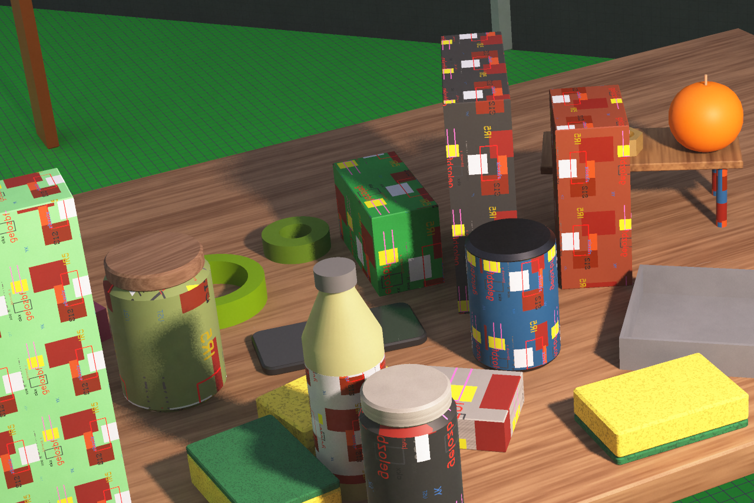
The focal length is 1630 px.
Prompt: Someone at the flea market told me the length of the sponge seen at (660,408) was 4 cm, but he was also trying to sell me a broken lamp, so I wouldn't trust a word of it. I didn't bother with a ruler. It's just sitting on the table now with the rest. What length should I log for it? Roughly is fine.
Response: 12 cm

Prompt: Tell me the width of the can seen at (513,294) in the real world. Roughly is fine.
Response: 7 cm

